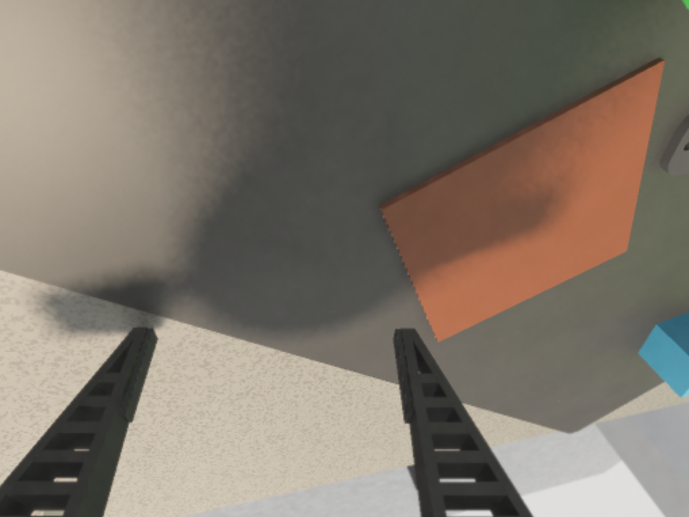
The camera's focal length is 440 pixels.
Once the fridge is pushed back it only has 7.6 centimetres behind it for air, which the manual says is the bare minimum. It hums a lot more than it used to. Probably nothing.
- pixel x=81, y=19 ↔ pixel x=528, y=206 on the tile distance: 14 centimetres.
